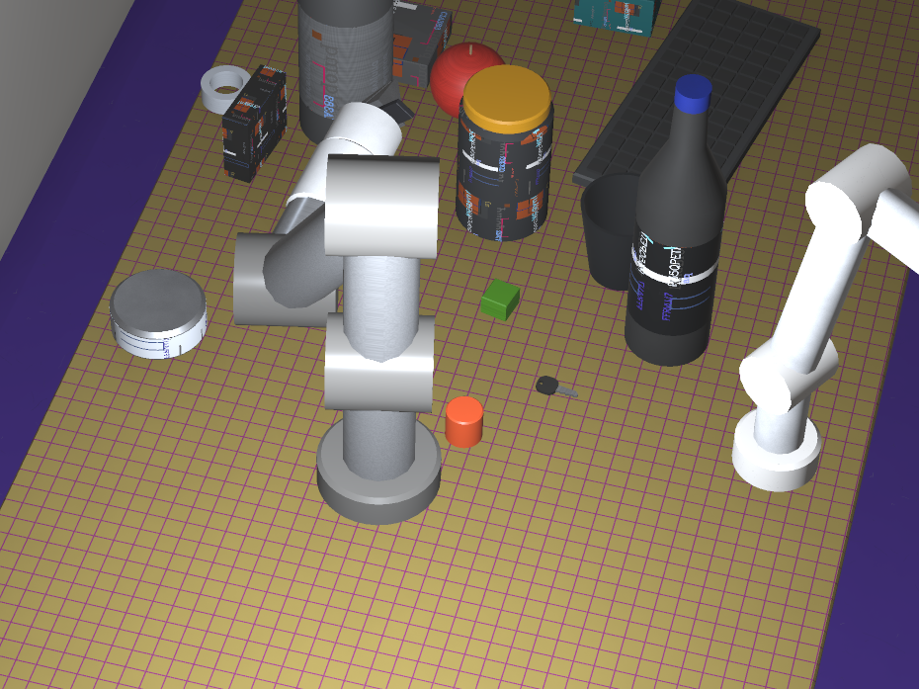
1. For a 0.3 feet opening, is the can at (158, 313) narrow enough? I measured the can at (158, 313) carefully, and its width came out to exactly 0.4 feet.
no
